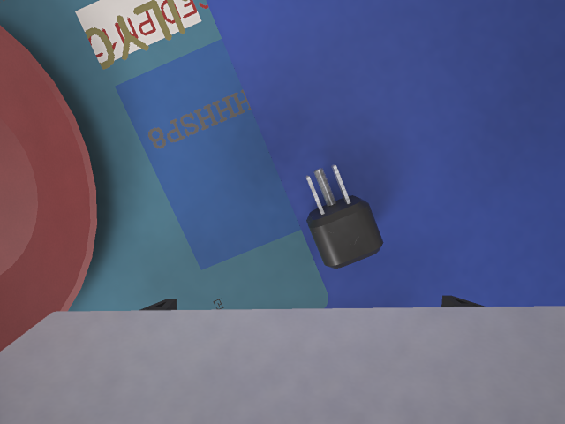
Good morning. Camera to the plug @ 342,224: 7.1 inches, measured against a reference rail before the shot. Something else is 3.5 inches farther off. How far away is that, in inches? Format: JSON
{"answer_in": 10.6}

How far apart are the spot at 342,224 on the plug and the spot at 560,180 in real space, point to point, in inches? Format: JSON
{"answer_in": 5.5}

